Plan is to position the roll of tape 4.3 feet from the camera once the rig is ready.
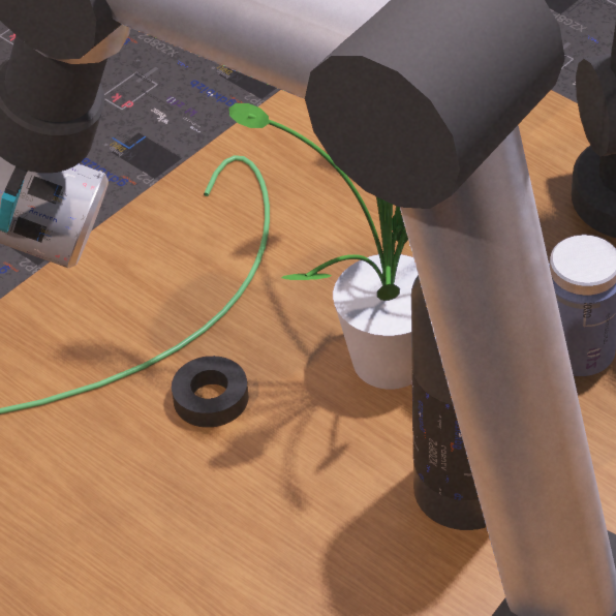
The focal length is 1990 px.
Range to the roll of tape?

5.5 feet

